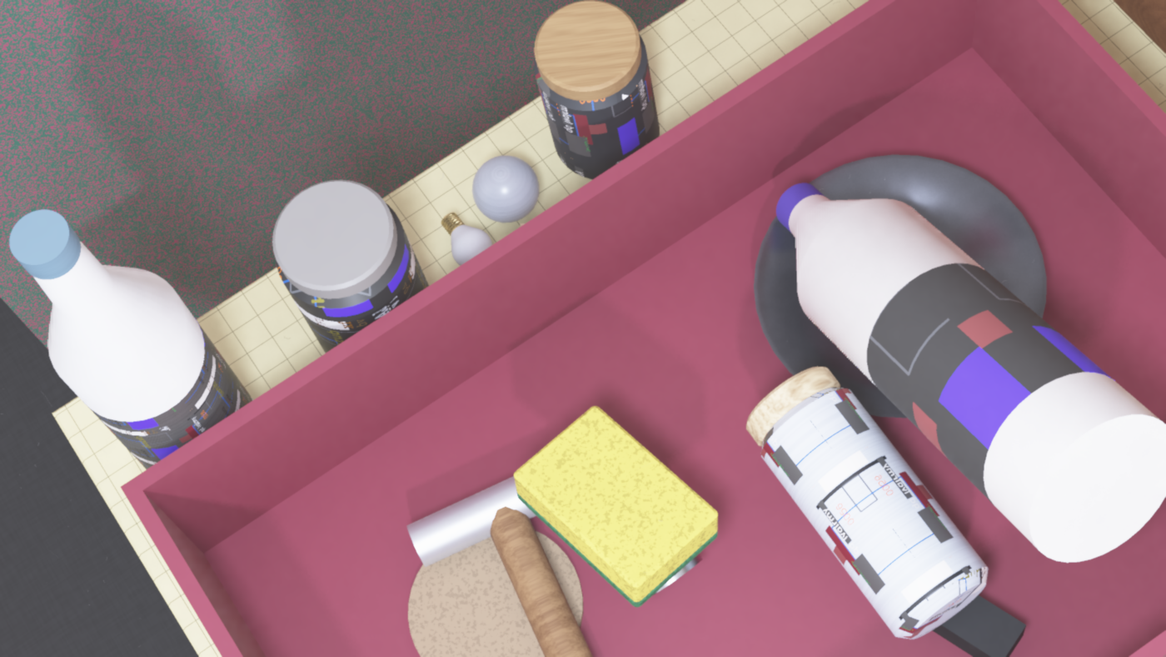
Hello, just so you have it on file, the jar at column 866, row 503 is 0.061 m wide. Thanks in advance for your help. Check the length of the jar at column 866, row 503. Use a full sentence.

The longest visible dimension of the jar at column 866, row 503 is 0.156 m.

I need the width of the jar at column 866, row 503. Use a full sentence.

The width across the jar at column 866, row 503 works out to 0.061 m.

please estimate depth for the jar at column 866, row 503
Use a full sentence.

The depth of the jar at column 866, row 503 is 1.101 m.

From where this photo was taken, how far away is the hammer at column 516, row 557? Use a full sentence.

The hammer at column 516, row 557 is at a depth of 1.174 m.

